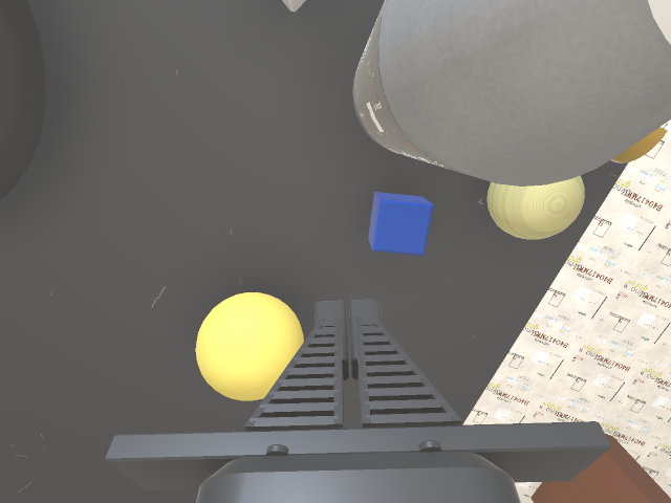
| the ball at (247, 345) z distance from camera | 17 cm |
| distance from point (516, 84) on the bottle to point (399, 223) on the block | 13 cm |
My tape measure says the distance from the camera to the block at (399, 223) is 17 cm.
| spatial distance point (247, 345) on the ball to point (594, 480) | 126 cm |
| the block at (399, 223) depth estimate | 17 cm |
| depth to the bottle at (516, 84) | 5 cm |
